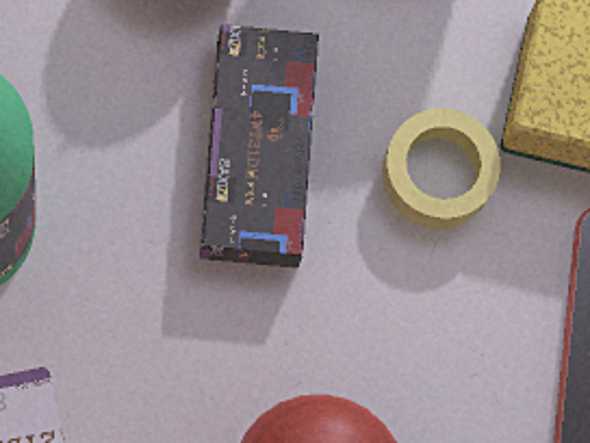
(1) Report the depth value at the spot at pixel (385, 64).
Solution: 120.8 cm.
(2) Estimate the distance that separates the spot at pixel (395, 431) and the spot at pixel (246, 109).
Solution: 14.9 cm.
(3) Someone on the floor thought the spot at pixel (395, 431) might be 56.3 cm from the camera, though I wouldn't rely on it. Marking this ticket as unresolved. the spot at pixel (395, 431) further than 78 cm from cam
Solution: Yes.
